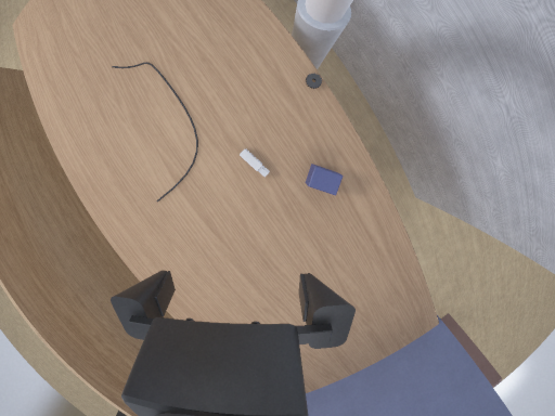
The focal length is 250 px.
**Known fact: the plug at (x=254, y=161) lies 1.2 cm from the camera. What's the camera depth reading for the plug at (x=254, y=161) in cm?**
Roughly 37.2 cm. The 1.2 cm figure must have the wrong number or unit.

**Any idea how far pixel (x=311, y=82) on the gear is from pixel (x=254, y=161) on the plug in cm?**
15.4 cm

